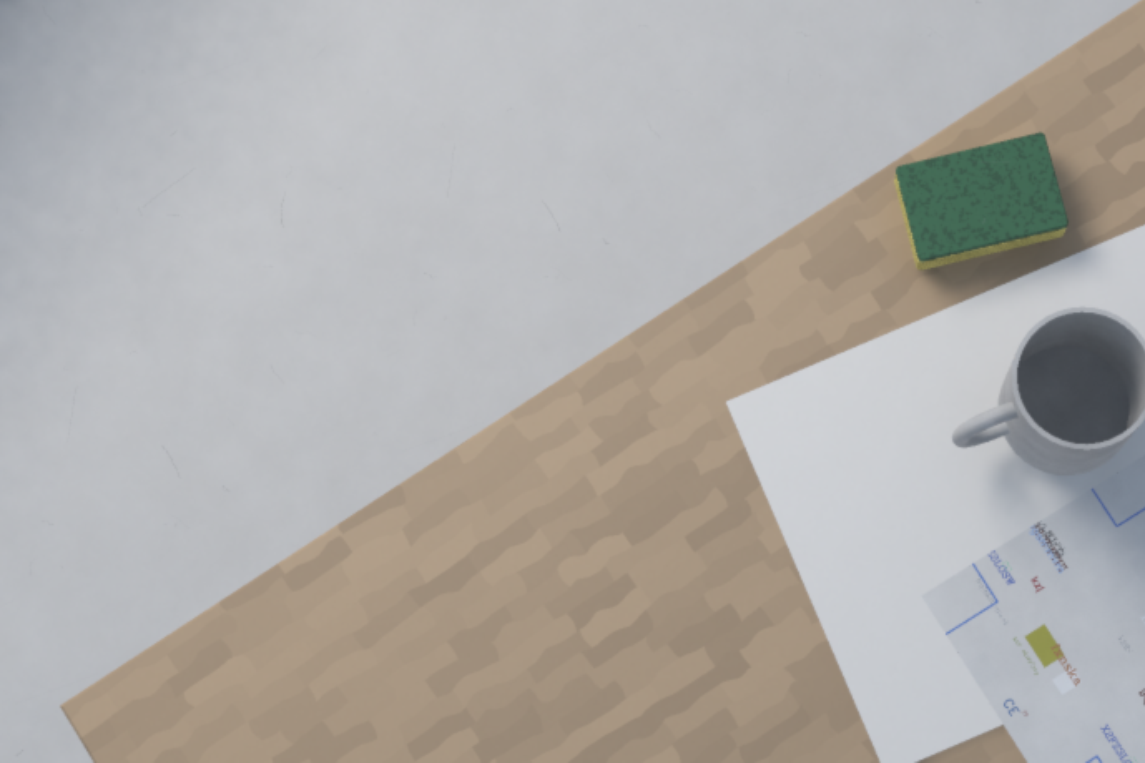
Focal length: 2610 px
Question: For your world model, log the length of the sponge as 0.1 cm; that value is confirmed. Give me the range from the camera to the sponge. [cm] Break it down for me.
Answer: 0.1 cm can't be right, so I'll go by the picture.
Real size: about 9.6 cm
Opposite edges: (905, 219), (1057, 183)
Size in the image = sqrt((1057 - 905)^2 + (219 - 183)^2) = 156 px
Depth = focal length * real size / size in the image = 2610 * 9.6 / 156 = 160.6 cm
